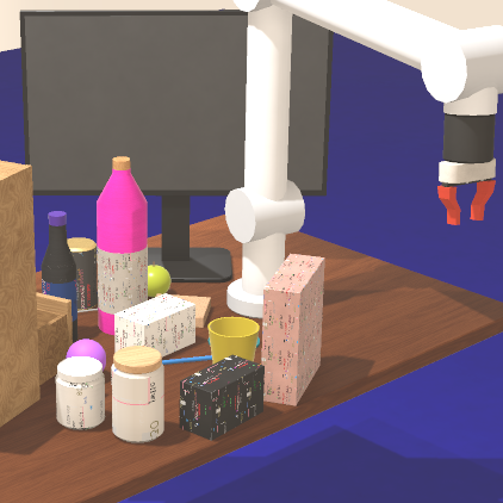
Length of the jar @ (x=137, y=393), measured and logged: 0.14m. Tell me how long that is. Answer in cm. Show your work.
Real span = 14.0 cm (your figure)
No estimate is needed, so the answer is 14.0 cm.
